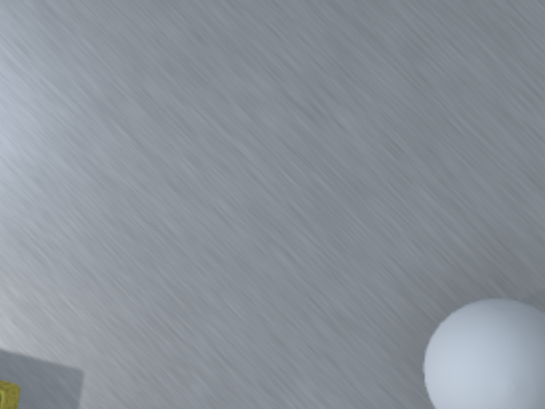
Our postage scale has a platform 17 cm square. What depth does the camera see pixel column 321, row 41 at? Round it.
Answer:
33 cm from the camera.
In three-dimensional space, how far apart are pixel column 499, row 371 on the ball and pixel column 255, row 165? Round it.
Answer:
Around 16 cm, point to point.
